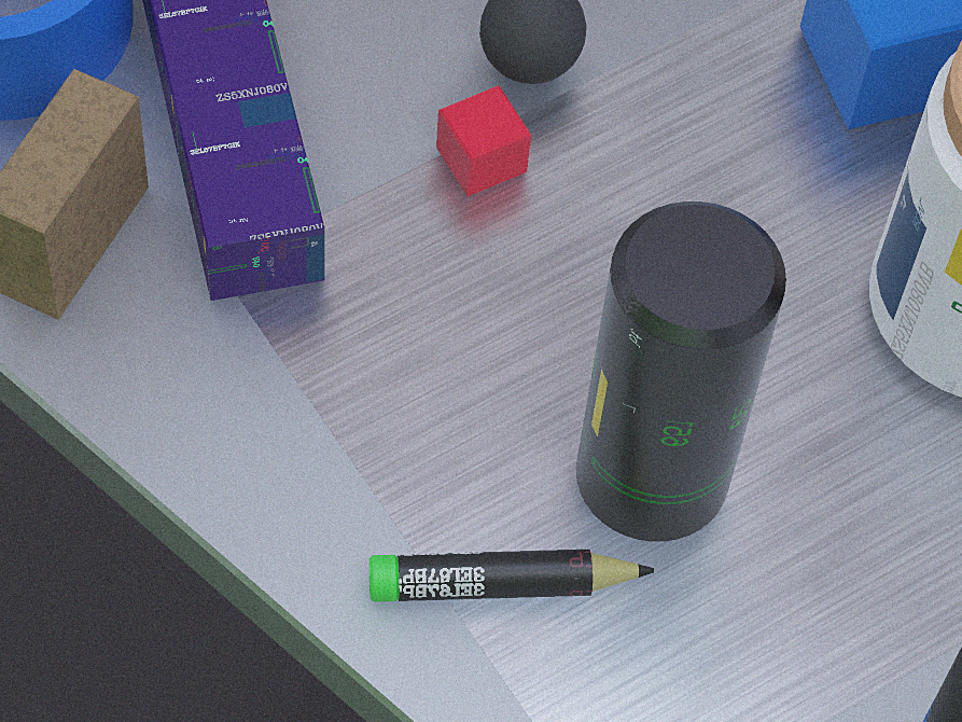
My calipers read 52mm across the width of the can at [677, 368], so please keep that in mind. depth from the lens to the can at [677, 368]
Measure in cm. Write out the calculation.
Physical span: about 5.2 cm (your figure)
Edges: (596, 348), (755, 394)
Span in pixels = sqrt((755 - 596)^2 + (394 - 348)^2) = 166 px
Focal length: about 2560 px
Depth = focal length * physical span / span in pixels = 2560 * 5.2 / 166 = 80.2 cm
